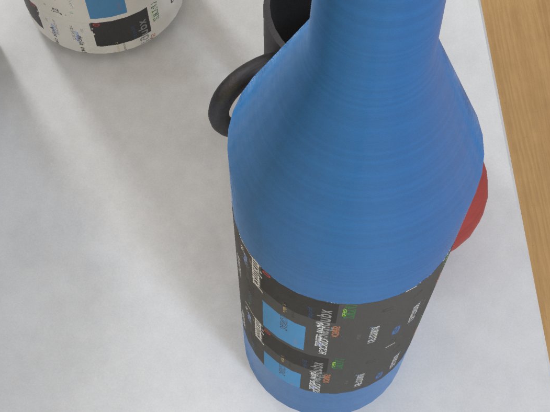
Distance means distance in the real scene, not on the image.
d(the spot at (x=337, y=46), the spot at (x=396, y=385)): 25.5cm
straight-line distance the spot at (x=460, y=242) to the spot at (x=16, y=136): 23.4cm
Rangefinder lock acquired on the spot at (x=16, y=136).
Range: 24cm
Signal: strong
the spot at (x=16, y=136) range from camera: 24cm
